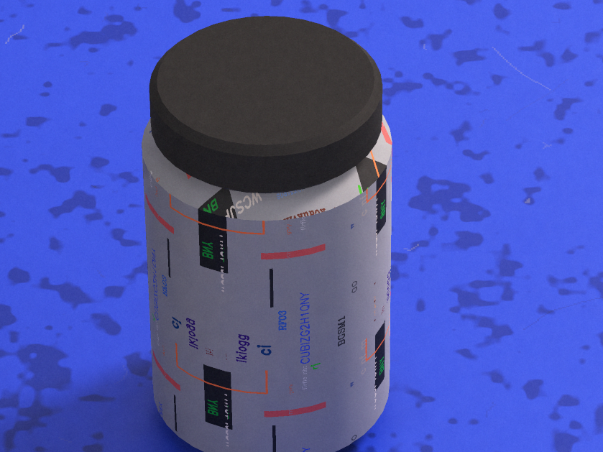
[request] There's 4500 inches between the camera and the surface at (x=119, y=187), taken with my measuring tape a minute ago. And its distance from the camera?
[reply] That 4500 inches doesn't fit this picture. I'd estimate 39.4 inches.
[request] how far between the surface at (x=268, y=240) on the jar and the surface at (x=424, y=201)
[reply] 5.9 inches.
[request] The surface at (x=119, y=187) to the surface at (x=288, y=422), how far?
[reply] 5.4 inches.
